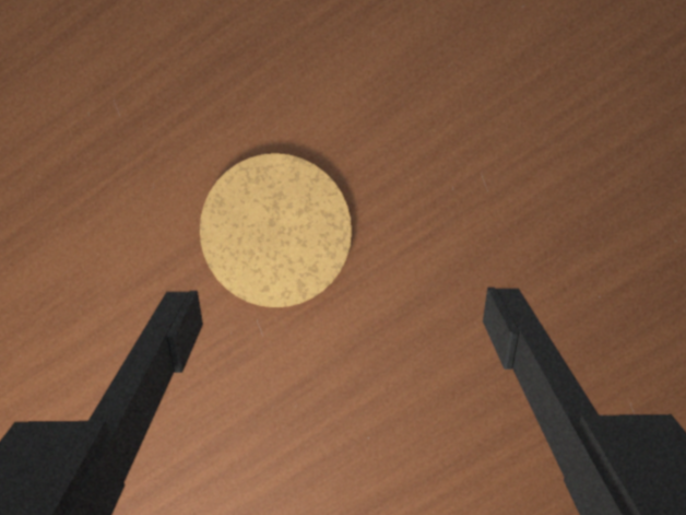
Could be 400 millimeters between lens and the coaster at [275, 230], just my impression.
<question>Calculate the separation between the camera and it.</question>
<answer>Around 287 millimeters.</answer>
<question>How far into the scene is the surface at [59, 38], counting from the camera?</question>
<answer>Around 295 millimeters.</answer>
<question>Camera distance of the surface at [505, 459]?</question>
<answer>Around 288 millimeters.</answer>
